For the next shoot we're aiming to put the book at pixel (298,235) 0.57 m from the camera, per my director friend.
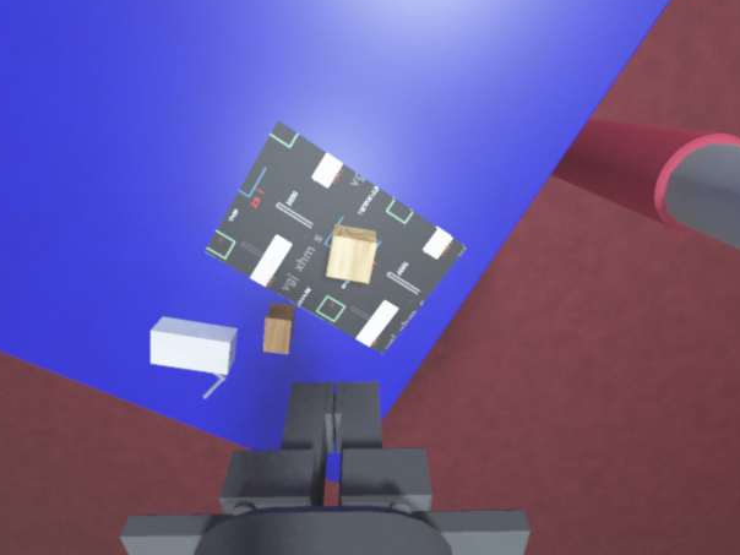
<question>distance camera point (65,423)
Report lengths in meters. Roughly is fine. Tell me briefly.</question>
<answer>Point (65,423) sits about 1.6 m away.</answer>
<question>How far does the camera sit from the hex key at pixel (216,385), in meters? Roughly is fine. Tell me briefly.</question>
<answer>That's 0.51 m.</answer>
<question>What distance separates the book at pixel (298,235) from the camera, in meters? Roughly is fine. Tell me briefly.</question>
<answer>About 0.44 m from the camera.</answer>
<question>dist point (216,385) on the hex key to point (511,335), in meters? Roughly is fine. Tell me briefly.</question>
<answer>About 1.19 m apart.</answer>
